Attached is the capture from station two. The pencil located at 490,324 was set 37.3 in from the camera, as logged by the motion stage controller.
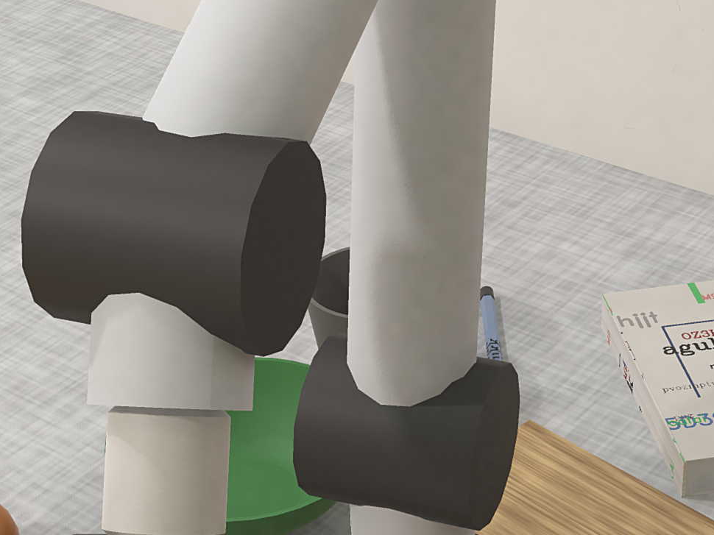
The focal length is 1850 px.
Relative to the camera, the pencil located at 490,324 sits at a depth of 37.3 in.
